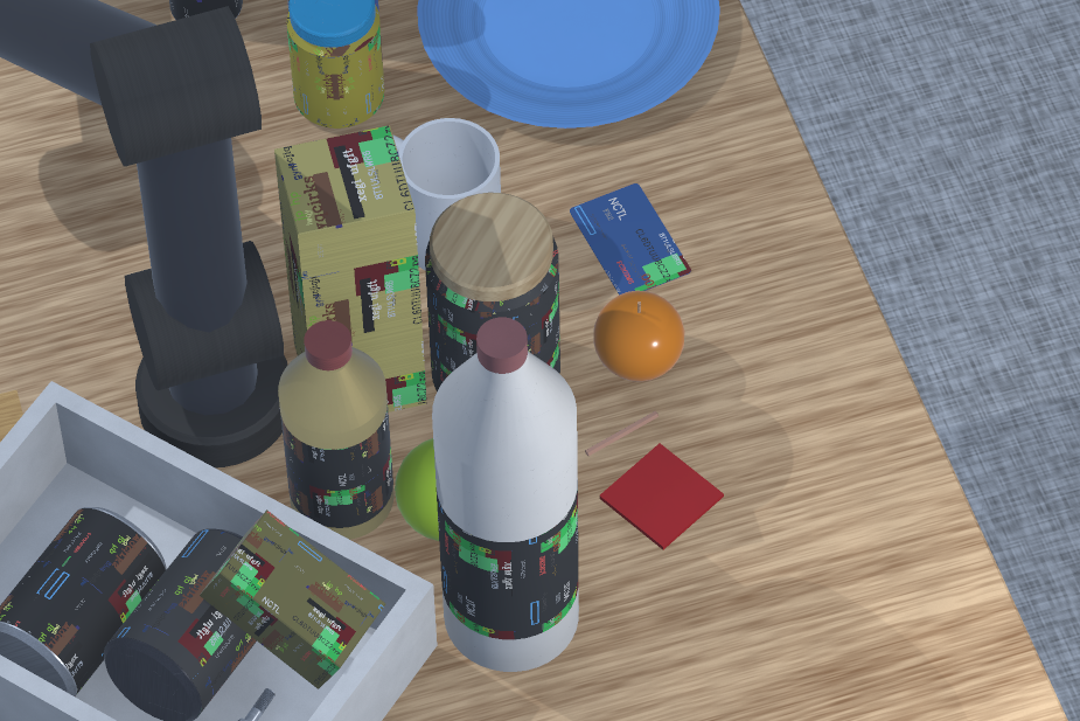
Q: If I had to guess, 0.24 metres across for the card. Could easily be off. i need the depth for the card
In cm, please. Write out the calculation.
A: Real size ≈ 5.3 cm
Edges: (598, 259), (661, 222)
Size in pixels = √((661 − 598)² + (259 − 222)²) = 73 px
Focal length ≈ 4220 px
Distance from the camera = focal length × real size ÷ size in pixels = 4220 × 5.3 ÷ 73 = 306.4 cm
